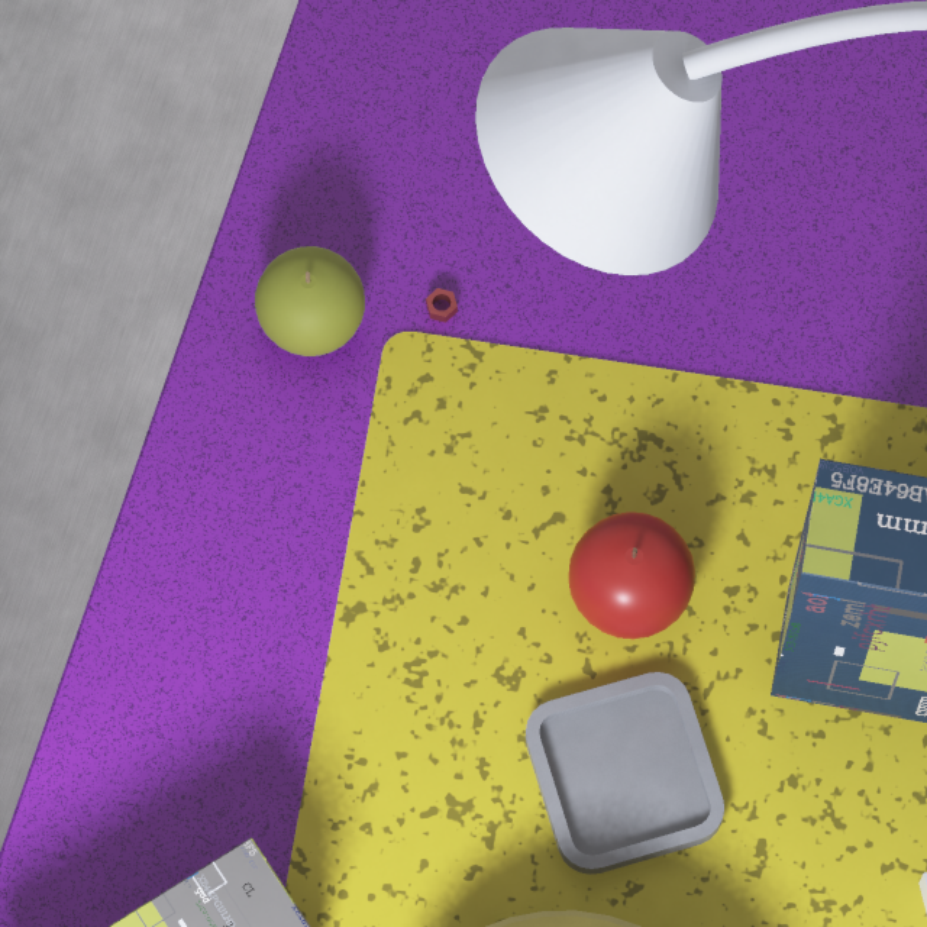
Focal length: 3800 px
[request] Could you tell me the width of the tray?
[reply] The tray: about 0.09 m.
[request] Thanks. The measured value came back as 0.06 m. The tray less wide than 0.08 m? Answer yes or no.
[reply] Yes
